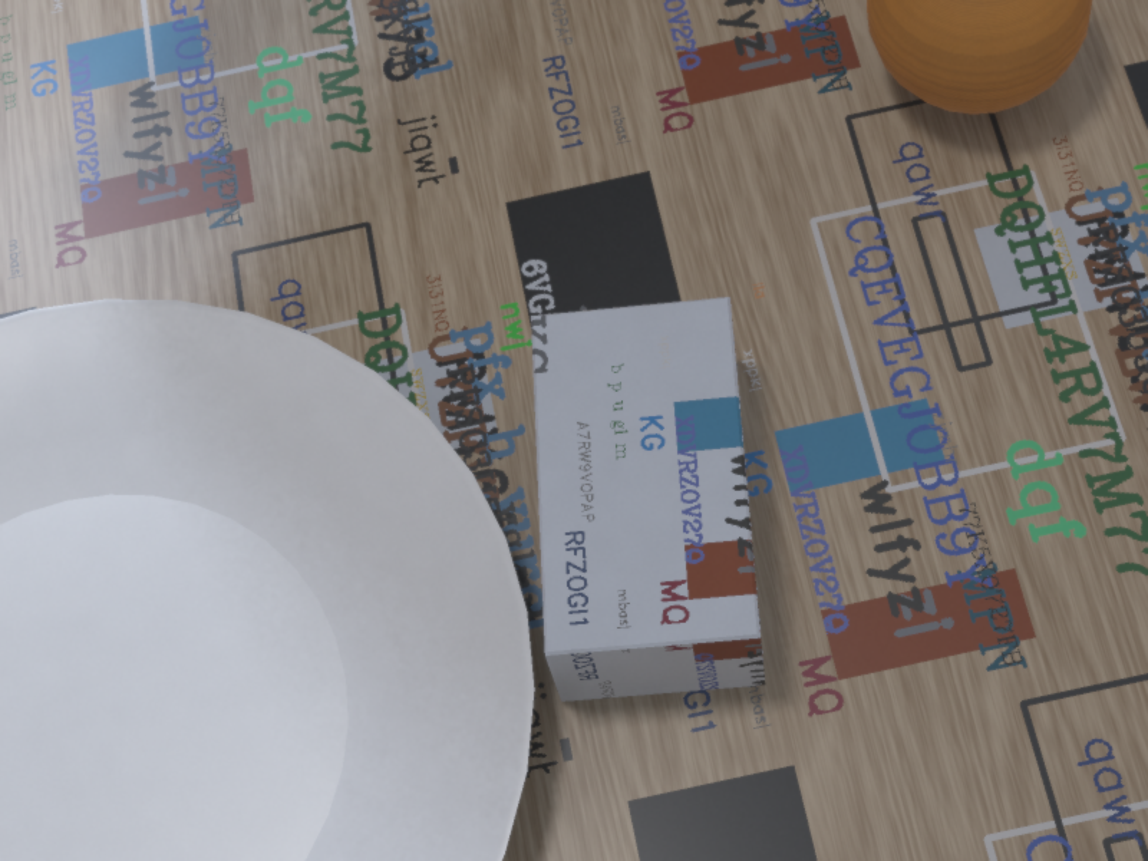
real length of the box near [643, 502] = 11 centimeters
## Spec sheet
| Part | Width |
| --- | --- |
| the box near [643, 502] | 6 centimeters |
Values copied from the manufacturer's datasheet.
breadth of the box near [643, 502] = 6 centimeters
